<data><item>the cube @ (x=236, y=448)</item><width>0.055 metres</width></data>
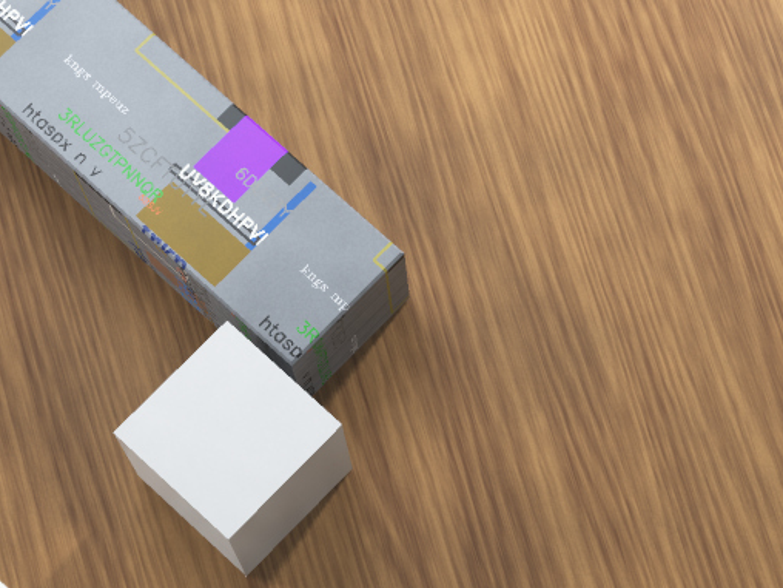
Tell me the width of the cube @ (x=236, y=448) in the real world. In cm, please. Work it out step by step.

Real span ~ 5.5 cm (as stated)
So the width is 5.5 cm.
